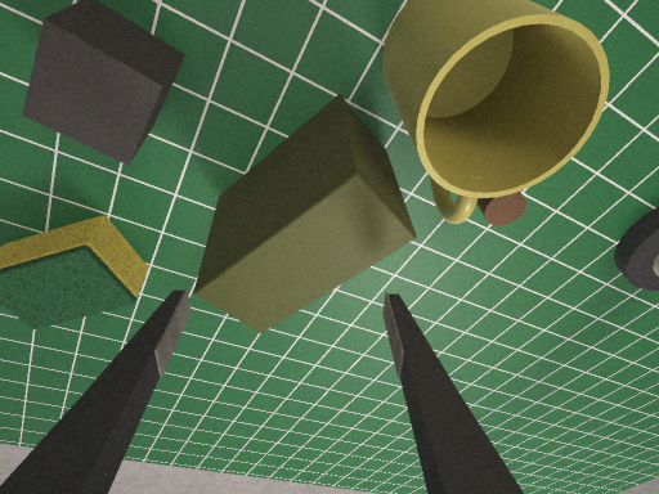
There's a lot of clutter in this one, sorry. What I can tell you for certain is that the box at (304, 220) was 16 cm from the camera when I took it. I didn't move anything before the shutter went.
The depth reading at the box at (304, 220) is 16 cm.
